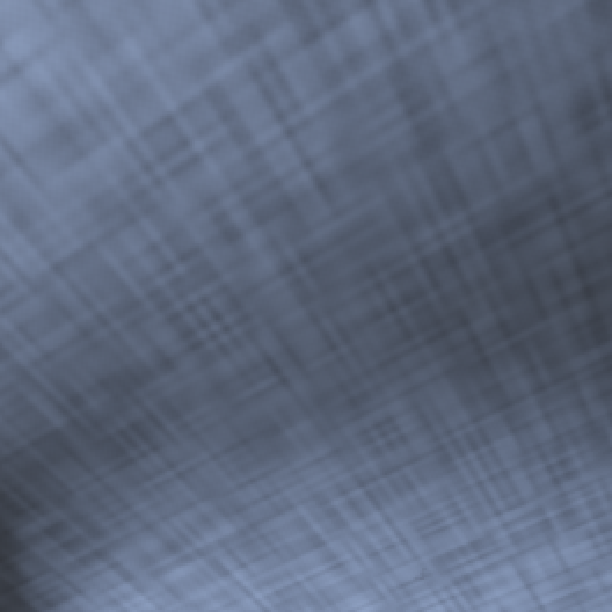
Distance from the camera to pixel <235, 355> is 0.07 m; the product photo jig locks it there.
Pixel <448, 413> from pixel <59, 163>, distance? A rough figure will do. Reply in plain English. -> It comes to 0.04 m.
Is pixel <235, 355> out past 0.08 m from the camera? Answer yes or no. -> no
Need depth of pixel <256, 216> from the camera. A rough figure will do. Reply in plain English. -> The camera is 0.06 m from pixel <256, 216>.
